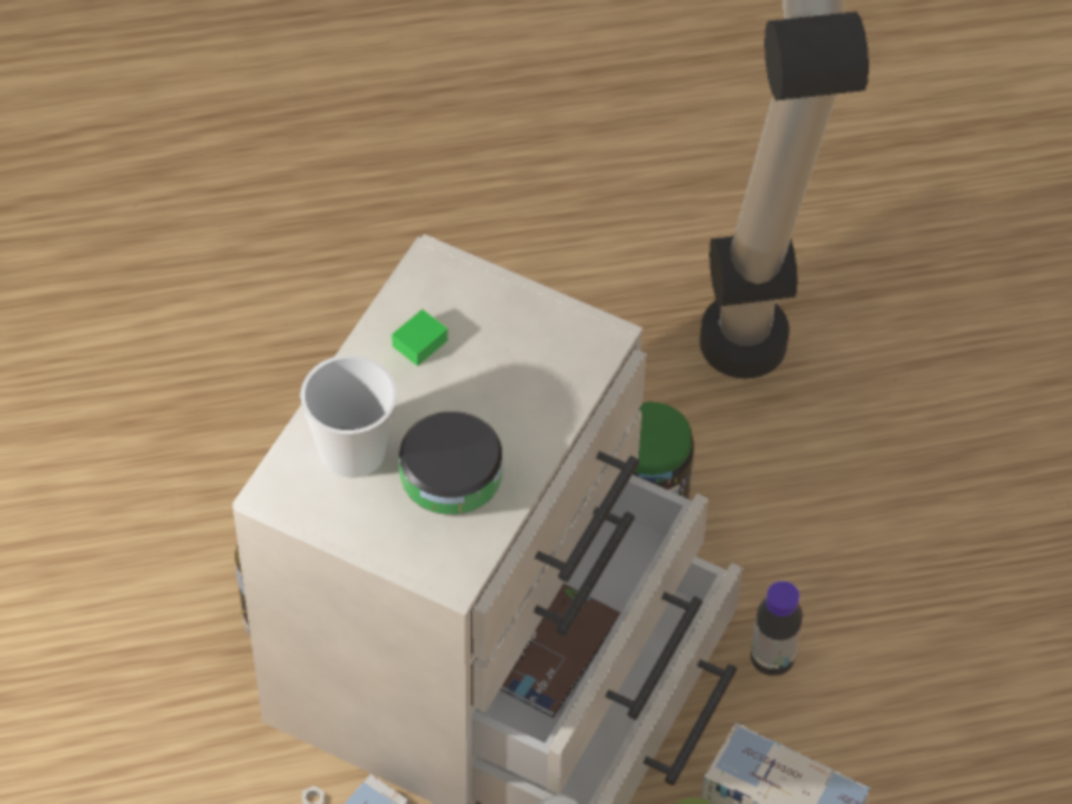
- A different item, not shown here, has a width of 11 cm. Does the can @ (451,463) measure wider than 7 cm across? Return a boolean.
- true
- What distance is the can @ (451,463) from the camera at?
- I'd say 232 cm.
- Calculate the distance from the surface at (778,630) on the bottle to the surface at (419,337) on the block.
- Roughly 46 cm in a straight line.
